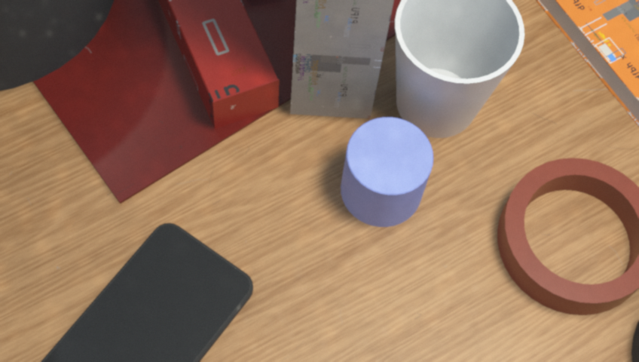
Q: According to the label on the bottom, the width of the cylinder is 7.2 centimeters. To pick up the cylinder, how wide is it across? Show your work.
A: Actual span = 7.2 cm (from the question)
No estimate is needed, so the answer is 7.2 cm.
